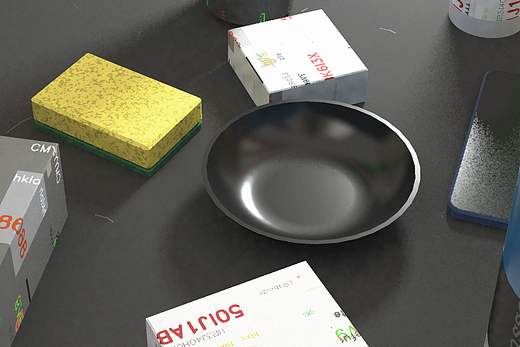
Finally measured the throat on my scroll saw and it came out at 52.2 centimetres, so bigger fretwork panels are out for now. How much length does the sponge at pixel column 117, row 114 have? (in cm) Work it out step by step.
Depth ≈ 81.6 cm
Endpoints: (50, 83), (185, 142)
Size in the image = √((185 - 50)² + (142 - 83)²) = 147 px
Focal length ≈ 1250 px
Physical size = depth × size in the image / focal length = 81.6 × 147 / 1250 = 9.6 cm
